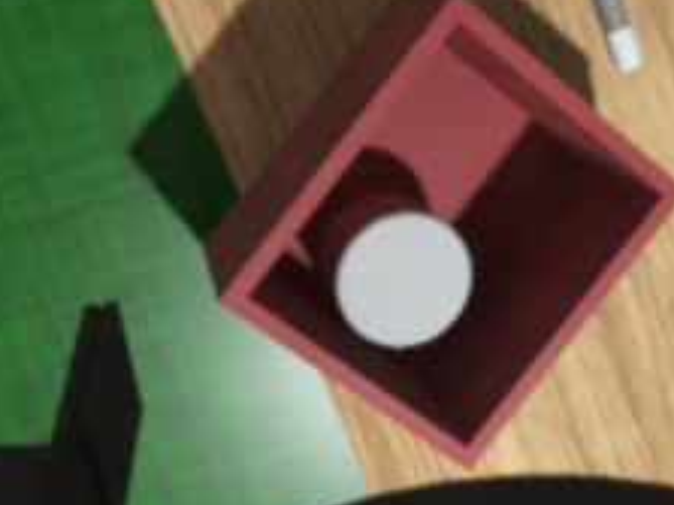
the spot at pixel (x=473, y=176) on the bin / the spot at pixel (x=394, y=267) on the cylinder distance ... 5cm
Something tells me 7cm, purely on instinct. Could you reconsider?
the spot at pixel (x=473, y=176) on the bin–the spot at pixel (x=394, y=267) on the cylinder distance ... 5cm
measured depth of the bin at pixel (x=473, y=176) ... 36cm
